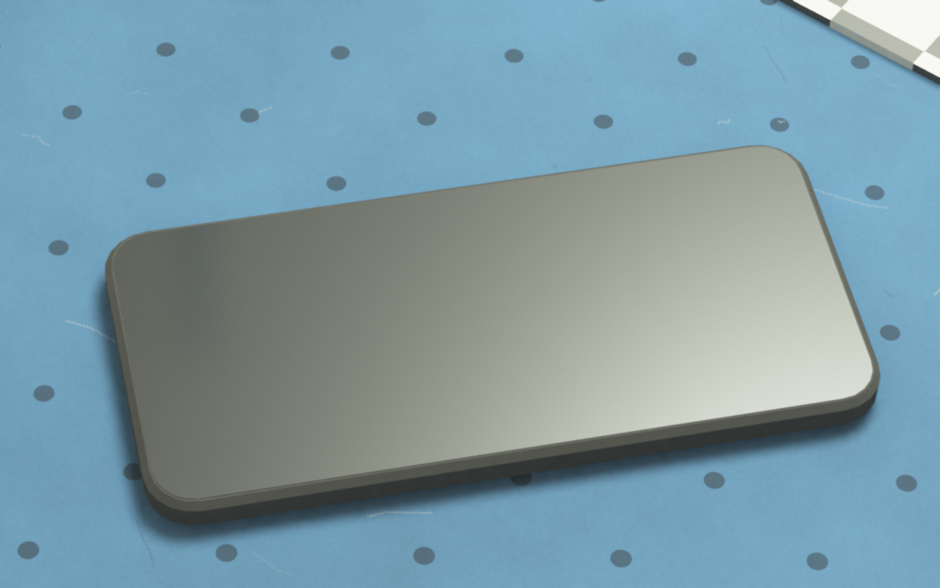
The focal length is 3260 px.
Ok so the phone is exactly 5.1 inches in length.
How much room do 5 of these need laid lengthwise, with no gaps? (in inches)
That comes to 25.5 inches.
